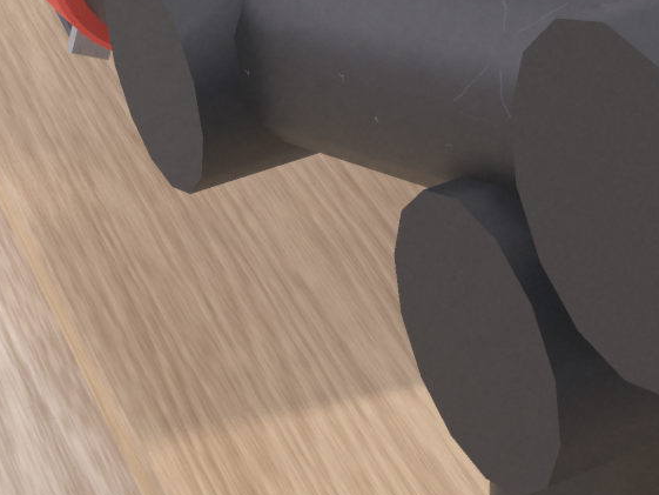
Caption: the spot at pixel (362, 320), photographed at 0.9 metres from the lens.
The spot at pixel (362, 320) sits 0.9 metres from the camera.
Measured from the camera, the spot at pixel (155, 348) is 0.89 metres away.
